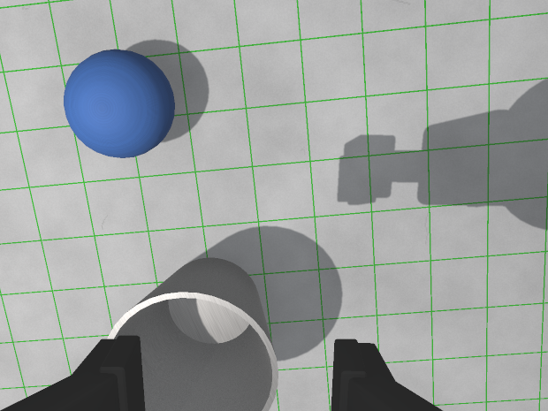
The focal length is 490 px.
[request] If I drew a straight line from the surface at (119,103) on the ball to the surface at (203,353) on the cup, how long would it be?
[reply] 16.7 centimeters
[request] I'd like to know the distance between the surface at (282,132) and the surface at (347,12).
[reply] 7.5 centimeters
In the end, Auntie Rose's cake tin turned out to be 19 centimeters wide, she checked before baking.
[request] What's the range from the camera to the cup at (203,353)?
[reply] 31.5 centimeters
